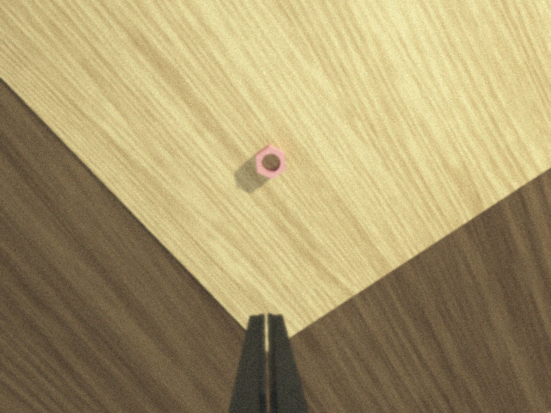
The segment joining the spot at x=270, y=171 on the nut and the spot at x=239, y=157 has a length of 0.8 inches.
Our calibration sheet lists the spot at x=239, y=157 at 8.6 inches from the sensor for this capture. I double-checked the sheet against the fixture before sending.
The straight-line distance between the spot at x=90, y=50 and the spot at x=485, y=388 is 13.8 inches.
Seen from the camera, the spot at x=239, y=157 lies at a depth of 8.6 inches.
